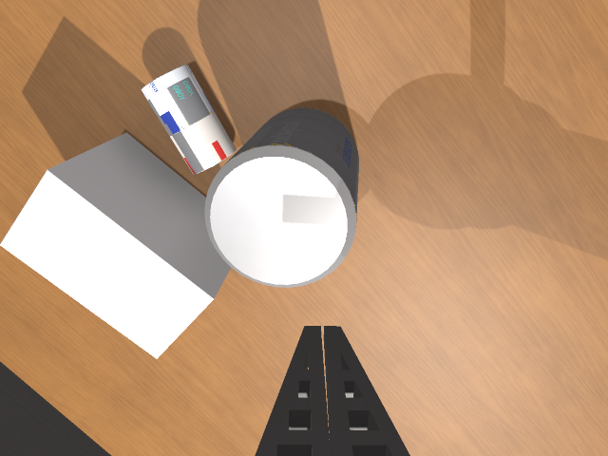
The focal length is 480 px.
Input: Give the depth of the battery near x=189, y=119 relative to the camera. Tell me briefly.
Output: Depth: 0.291 m.
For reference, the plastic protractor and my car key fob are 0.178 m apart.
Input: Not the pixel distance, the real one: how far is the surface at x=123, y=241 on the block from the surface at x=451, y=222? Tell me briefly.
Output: 0.214 m or so.
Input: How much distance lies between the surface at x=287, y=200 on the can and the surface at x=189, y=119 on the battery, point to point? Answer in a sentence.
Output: The distance is about 0.109 m.
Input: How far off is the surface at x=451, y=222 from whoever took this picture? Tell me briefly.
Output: 0.331 m, roughly.
